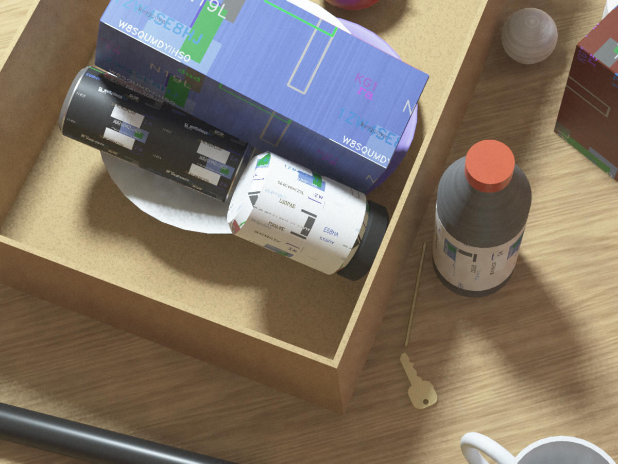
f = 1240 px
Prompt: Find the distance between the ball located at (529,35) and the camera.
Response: The scene depth at the ball located at (529,35) is 935 mm.

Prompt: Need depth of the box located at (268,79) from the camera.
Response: The box located at (268,79) sits 806 mm from the camera.

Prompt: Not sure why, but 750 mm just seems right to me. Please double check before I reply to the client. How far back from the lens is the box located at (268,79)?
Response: The camera sees the box located at (268,79) at a depth of 806 mm.

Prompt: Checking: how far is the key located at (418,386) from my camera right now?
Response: The range from the camera to the key located at (418,386) is 876 mm.

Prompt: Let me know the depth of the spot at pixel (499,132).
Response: Seen from the camera, the spot at pixel (499,132) lies at a depth of 951 mm.

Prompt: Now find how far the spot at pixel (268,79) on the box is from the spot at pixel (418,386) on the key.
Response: The spot at pixel (418,386) on the key and the spot at pixel (268,79) on the box are 243 mm apart.

